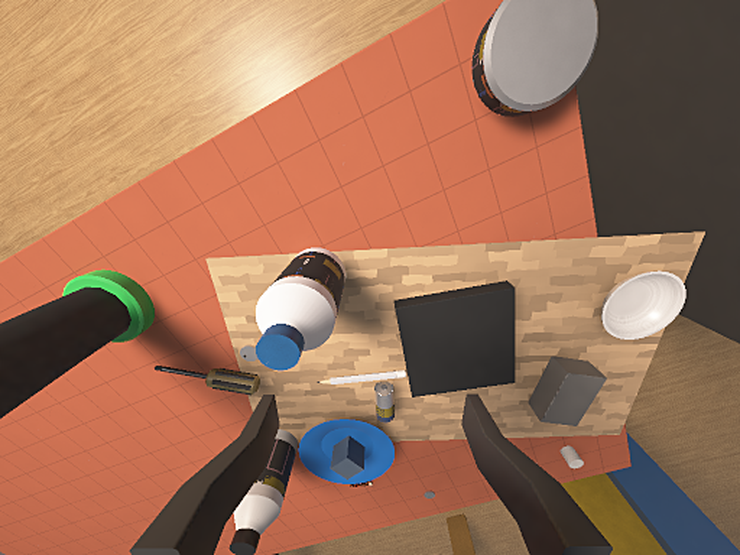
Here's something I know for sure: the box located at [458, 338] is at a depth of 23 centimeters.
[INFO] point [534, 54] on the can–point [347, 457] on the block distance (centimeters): 34.9
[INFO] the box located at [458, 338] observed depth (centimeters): 23
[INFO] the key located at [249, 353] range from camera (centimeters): 25.5
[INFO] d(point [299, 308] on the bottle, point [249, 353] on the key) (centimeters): 14.6
